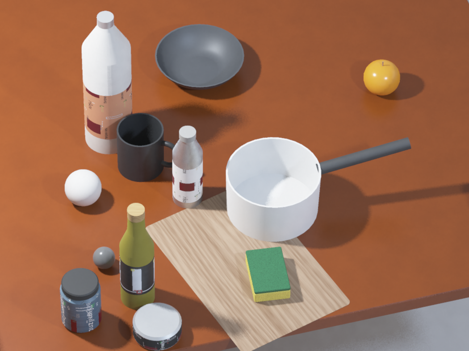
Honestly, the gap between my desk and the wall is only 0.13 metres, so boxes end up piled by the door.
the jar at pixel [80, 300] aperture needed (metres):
0.07
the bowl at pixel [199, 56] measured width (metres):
0.17
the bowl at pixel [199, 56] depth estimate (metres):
5.21
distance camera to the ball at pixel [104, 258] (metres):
4.83
